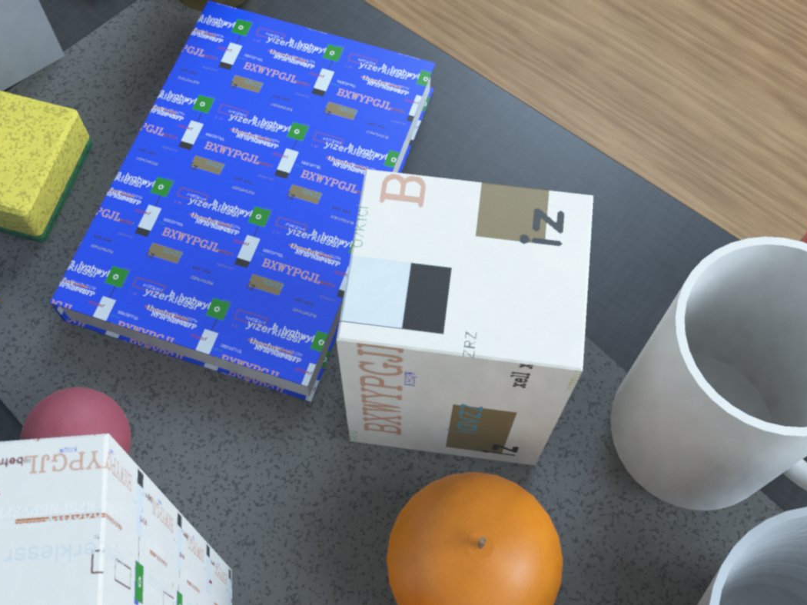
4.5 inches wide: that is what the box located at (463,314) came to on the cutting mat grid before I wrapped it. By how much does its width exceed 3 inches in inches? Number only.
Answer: 1.5
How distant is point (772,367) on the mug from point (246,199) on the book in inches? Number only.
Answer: 13.6
